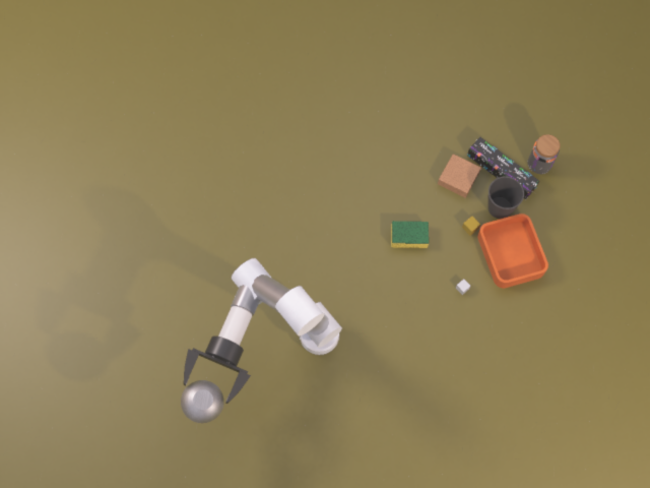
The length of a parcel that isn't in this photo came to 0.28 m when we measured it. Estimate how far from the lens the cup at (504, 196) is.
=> 2.55 m
